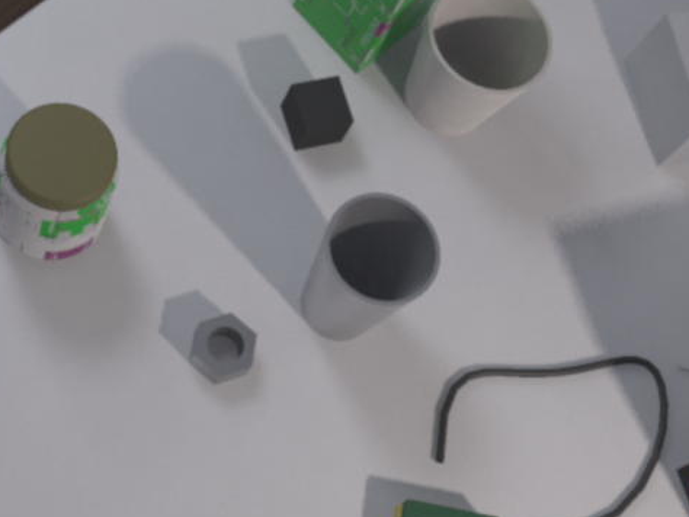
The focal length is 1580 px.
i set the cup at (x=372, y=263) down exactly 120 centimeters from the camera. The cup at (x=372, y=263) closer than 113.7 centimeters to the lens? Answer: no
